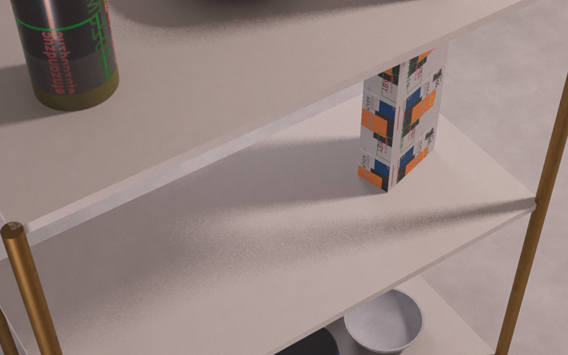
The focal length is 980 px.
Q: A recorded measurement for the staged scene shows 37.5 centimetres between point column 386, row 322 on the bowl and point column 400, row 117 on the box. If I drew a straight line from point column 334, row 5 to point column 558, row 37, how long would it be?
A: About 98.5 centimetres
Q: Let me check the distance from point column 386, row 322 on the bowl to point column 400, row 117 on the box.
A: 37.5 centimetres
